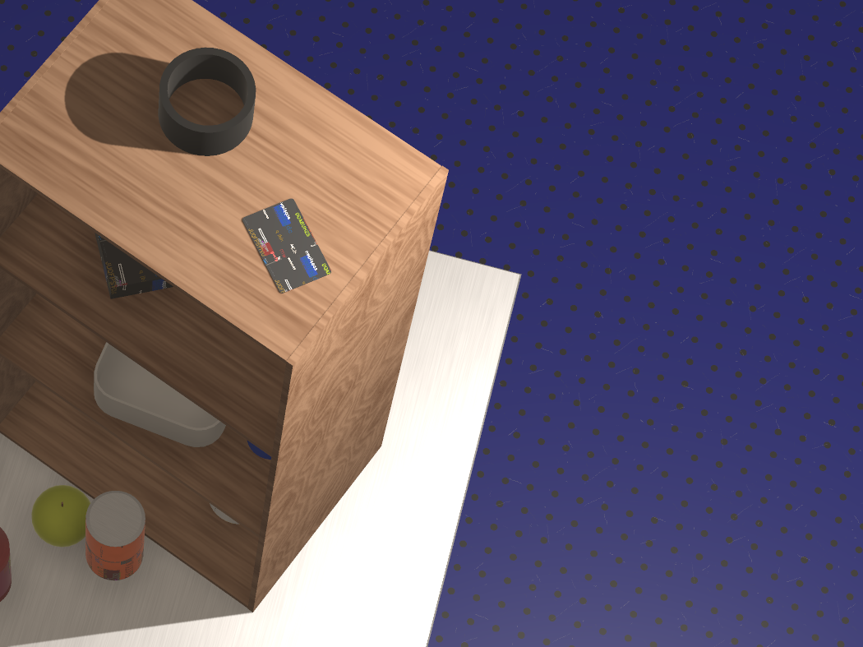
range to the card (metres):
2.87
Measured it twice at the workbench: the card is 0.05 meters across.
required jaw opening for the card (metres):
0.05
